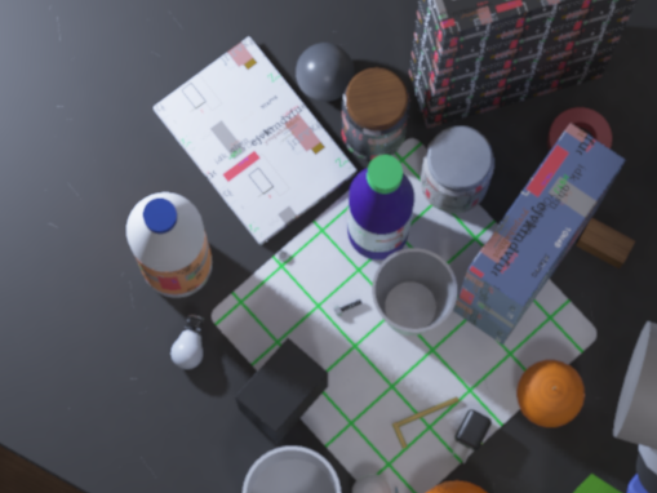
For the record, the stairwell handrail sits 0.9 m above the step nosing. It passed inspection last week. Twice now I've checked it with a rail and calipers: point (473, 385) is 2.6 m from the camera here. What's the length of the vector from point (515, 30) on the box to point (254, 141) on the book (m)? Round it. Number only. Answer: 0.5
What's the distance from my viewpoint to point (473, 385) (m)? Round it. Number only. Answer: 2.6
